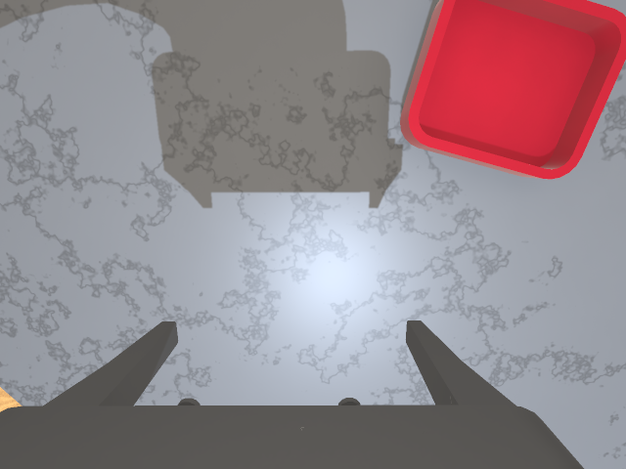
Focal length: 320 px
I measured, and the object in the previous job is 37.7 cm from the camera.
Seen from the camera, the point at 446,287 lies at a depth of 23.1 cm.
